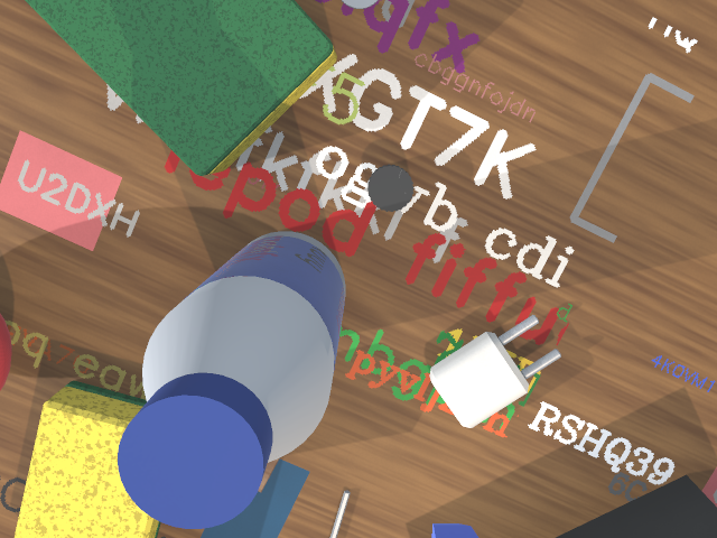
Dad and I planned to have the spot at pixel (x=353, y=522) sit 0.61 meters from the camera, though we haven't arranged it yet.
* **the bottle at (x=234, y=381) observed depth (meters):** 0.147
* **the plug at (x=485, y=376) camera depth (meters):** 0.283
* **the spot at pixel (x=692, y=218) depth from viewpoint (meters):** 0.284
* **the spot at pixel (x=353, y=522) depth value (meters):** 0.315
